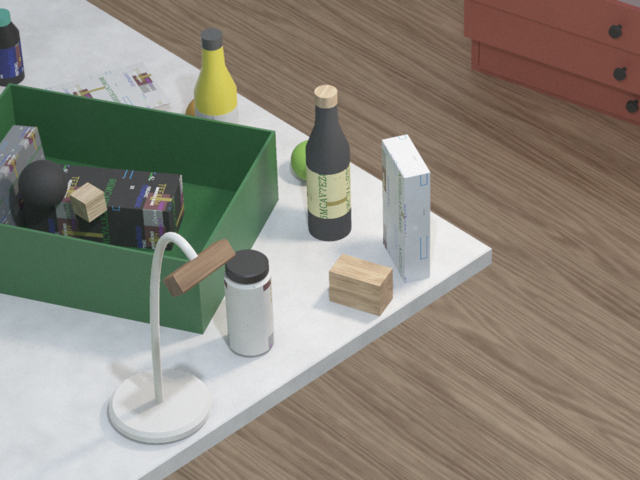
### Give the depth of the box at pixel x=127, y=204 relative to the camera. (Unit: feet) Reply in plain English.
About 10.5 feet from the camera.

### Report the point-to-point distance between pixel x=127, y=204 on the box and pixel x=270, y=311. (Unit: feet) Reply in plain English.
I get 1 foot.

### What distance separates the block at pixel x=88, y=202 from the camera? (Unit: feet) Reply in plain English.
Close to 10.4 feet.

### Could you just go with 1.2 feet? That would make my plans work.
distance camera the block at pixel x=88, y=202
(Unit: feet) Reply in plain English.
The camera is 10.4 feet from the block at pixel x=88, y=202.

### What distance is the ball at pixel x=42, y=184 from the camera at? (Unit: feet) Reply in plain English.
It's roughly 10.4 feet from the lens.

